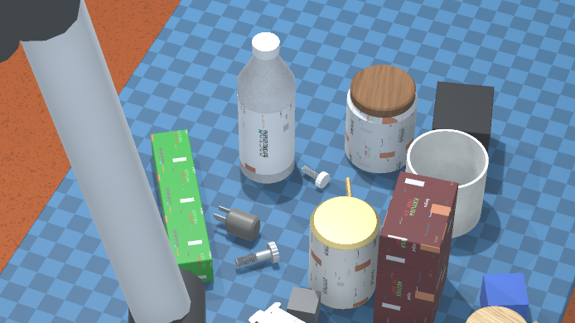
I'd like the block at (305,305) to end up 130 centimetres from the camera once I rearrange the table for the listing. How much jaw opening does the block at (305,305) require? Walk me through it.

Distance: about 168.1 cm
Edge pixels: (288, 301), (319, 310)
Size in the image = sqrt((319 - 288)^2 + (310 - 301)^2) = 32 px
Focal length: about 1570 px
True size = distance * size in the image / focal length = 168.1 * 32 / 1570 = 3.4 cm
